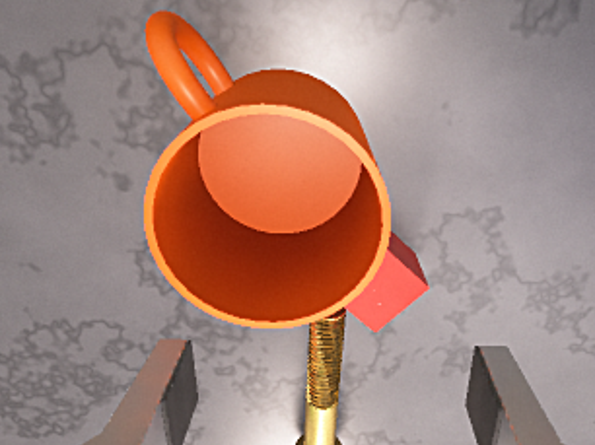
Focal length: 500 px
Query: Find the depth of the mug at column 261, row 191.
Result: 25.8 cm
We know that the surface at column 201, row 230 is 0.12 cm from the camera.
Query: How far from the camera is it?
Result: Roughly 22.9 cm. The 0.12 cm figure must have the wrong number or unit.
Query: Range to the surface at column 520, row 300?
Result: 28.7 cm
